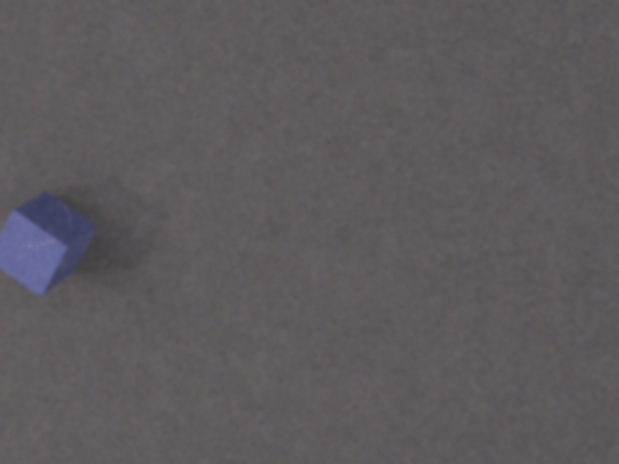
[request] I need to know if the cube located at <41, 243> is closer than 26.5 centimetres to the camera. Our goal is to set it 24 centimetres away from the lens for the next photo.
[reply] no
